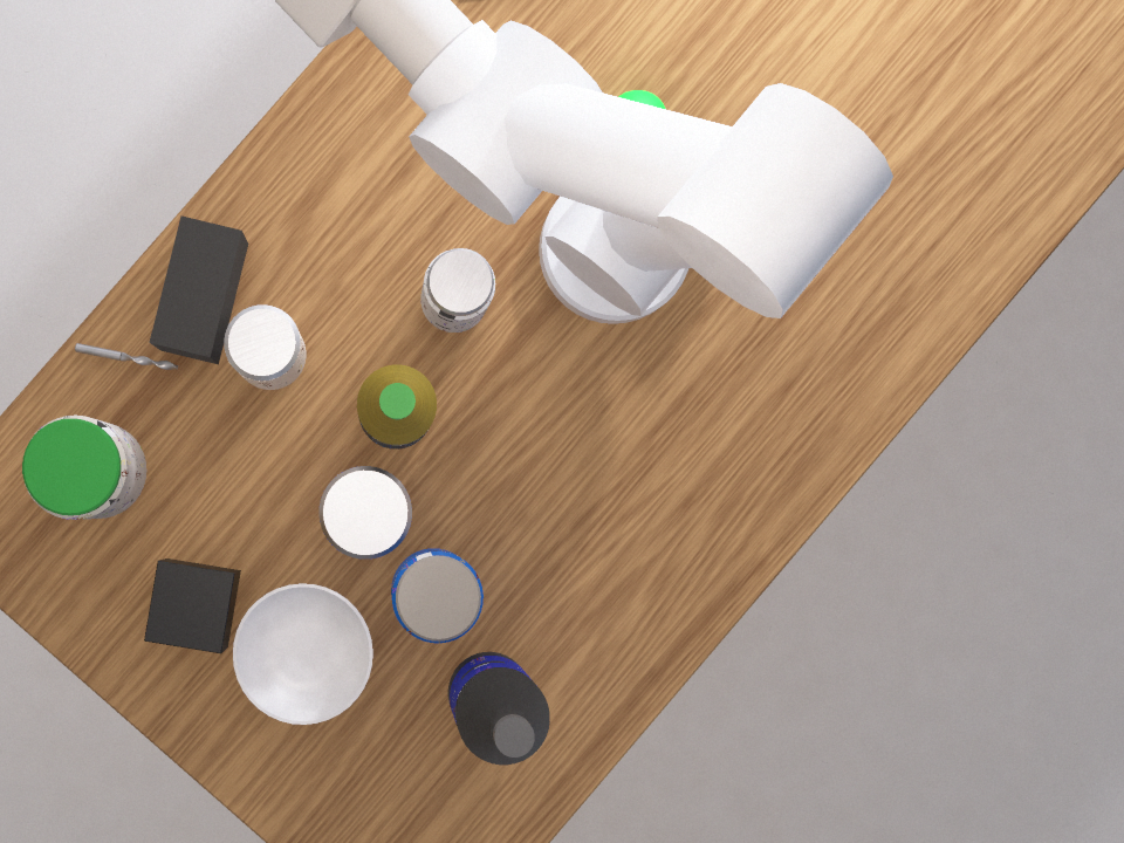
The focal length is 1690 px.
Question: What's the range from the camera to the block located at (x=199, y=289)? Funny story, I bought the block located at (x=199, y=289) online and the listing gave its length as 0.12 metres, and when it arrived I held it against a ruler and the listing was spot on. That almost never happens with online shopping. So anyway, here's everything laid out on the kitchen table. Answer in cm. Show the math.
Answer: Physical size = 12.0 cm (your figure)
Endpoints: (183, 355), (215, 224)
Apparent size = sqrt((215 - 183)**2 + (355 - 224)**2) = 135 px
Depth = focal length * physical size / apparent size = 1690 * 12.0 / 135 = 150.2 cm
